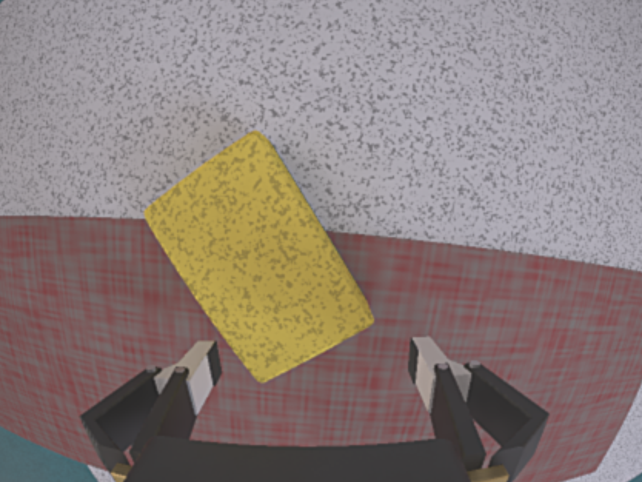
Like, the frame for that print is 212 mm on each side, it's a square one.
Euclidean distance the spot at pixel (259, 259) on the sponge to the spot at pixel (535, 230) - 163 mm
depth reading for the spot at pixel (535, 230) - 180 mm
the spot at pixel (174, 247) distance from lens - 148 mm
